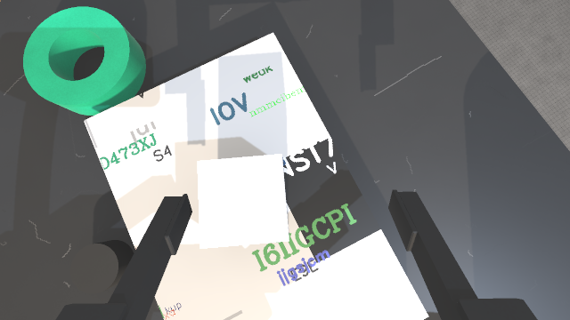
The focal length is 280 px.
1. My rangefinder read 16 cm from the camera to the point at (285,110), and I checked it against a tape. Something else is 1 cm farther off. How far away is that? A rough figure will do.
17 cm
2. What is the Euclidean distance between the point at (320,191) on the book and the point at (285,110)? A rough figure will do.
5 cm
